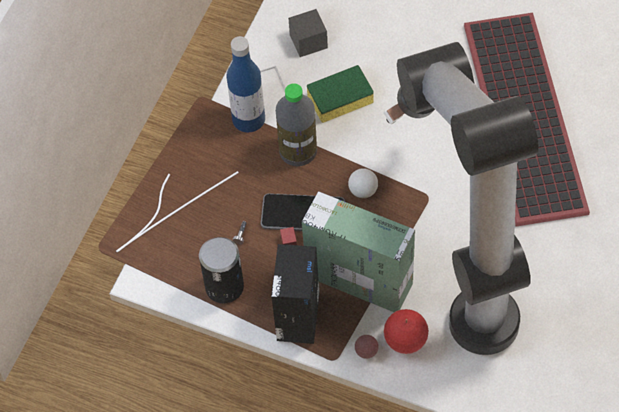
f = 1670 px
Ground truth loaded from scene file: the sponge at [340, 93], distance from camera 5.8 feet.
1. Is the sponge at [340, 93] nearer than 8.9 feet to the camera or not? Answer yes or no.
Yes
